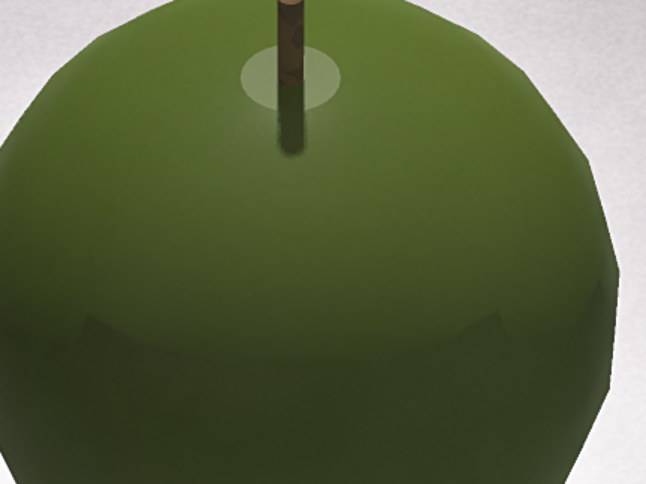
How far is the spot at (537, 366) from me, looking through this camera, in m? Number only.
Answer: 0.34
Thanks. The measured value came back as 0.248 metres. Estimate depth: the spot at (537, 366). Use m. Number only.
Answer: 0.248
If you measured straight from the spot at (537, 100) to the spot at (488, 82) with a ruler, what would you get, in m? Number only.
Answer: 0.006
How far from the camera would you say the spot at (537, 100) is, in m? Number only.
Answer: 0.258
